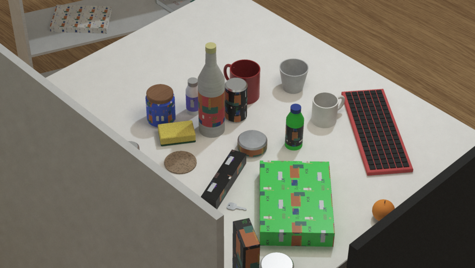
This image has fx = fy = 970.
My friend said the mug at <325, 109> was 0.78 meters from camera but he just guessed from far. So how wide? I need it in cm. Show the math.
Distance from the camera ≈ 279.9 cm
Endpoints: (312, 107), (337, 112)
Apparent size = √((337 - 312)² + (112 - 107)²) = 25 px
Actual size = distance from the camera · apparent size / focal length = 279.9 · 25 / 970 = 7.2 cm
